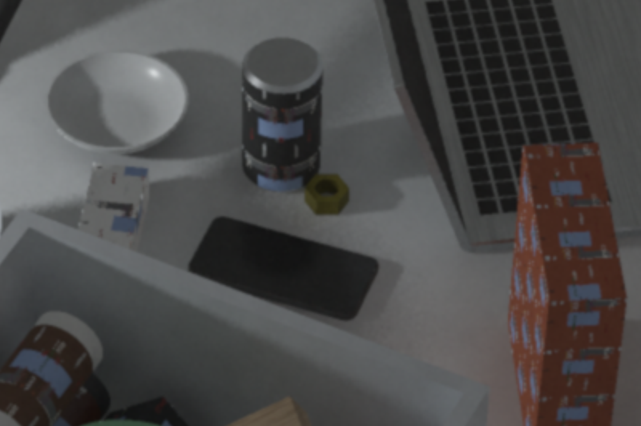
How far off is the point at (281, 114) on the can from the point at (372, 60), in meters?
~0.21 meters.
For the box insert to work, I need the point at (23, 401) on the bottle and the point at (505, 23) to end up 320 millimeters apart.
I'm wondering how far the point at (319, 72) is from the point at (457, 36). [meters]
~0.23 meters.
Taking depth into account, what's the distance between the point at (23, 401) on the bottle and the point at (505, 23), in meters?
~0.72 meters.
